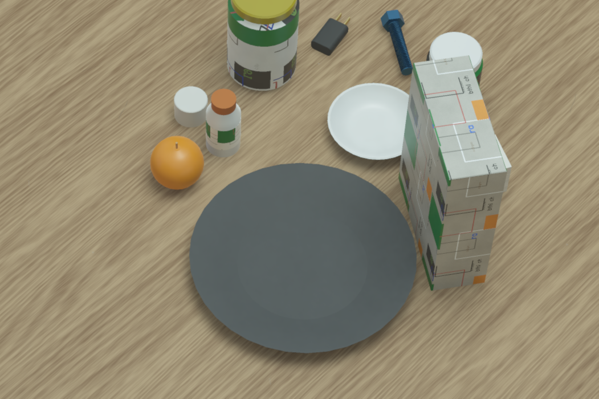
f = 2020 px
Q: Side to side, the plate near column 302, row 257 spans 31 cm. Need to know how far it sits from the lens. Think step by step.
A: Physical size = 31.0 cm (given)
Edges: (190, 249), (416, 266)
Size in the image = √((416 − 190)² + (266 − 249)²) = 227 px
Depth = focal length × physical size / size in the image = 2020 × 31.0 / 227 = 275.9 cm
